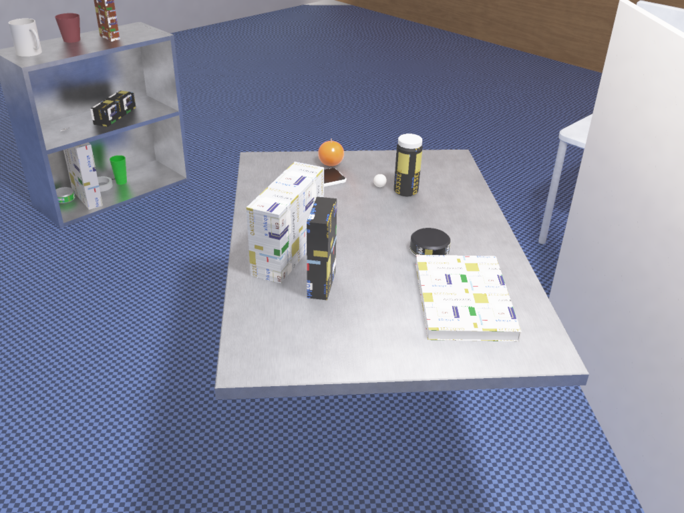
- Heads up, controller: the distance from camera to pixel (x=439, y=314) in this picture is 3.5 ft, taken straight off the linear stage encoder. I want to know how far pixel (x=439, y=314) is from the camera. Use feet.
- The depth is 3.5 ft.
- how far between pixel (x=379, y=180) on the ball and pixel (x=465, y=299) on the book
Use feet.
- 1.4 ft
